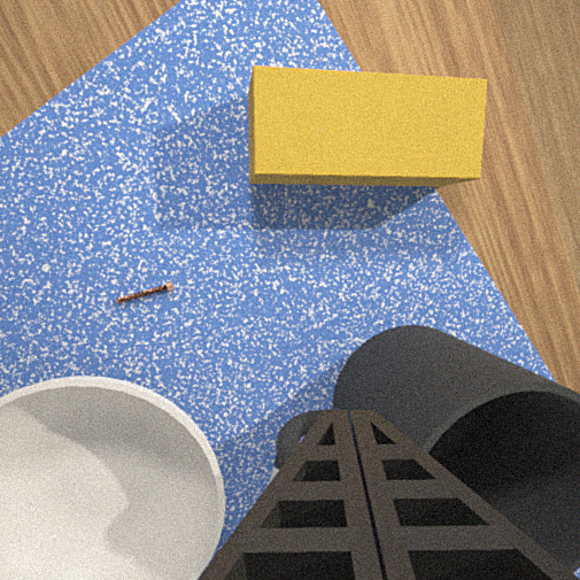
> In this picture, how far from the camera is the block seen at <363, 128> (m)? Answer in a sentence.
It's about 0.175 m away.
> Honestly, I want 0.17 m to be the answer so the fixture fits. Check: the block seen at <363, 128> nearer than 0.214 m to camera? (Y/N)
Y.
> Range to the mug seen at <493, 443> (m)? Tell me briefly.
Maybe 0.216 m.
